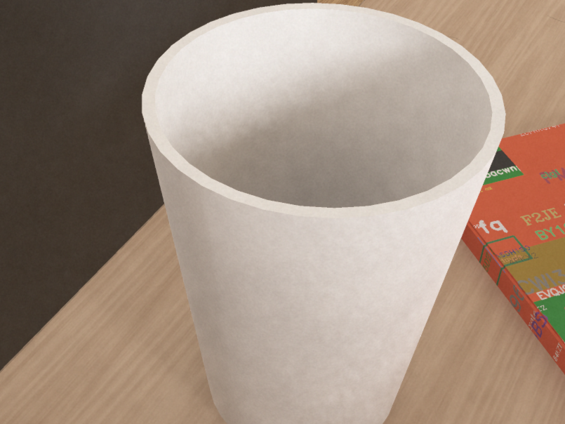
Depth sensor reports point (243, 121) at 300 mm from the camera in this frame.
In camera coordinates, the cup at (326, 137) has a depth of 311 mm.
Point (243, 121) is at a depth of 300 mm.
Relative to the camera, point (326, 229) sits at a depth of 216 mm.
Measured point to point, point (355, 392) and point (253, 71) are 108 mm apart.
